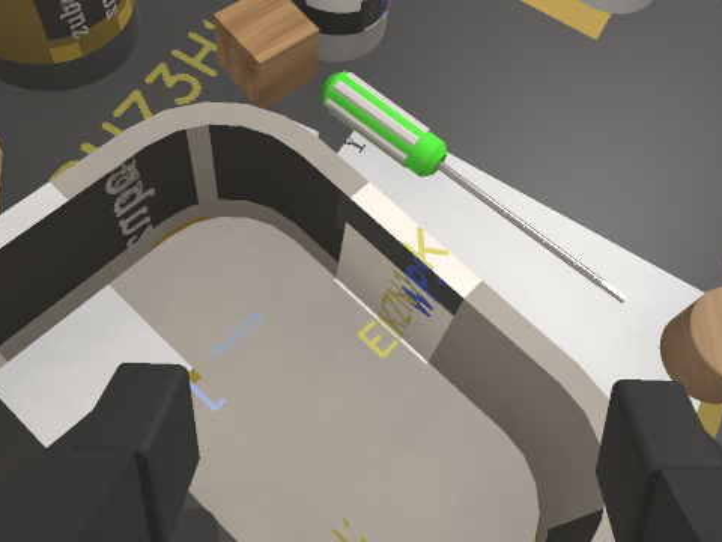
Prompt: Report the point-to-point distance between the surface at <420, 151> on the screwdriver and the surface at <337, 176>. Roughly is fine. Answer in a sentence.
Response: It comes to 0.07 m.

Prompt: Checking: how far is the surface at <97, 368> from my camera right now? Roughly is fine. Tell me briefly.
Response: Estimated at 0.24 m.

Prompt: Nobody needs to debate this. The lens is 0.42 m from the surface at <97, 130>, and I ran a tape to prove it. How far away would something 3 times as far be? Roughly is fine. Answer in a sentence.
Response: That comes to 1.26 m.

